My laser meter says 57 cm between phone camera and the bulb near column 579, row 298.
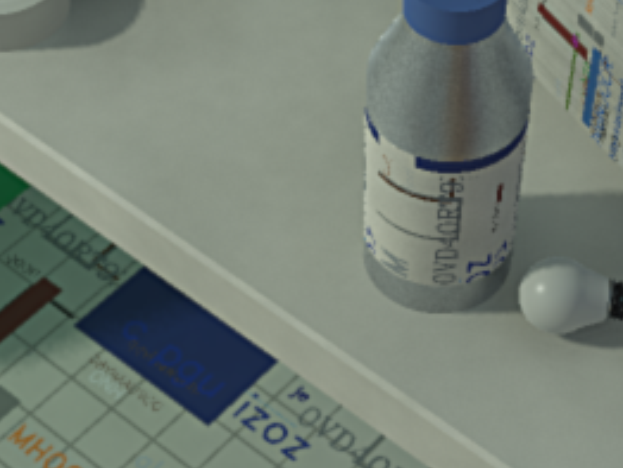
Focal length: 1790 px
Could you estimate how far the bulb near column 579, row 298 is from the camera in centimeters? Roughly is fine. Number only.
57
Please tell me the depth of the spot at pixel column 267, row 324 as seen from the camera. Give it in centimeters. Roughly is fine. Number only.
60
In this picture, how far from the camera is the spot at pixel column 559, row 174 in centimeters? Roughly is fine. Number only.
63
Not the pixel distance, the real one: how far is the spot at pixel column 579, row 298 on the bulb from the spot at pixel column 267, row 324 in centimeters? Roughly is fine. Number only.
11
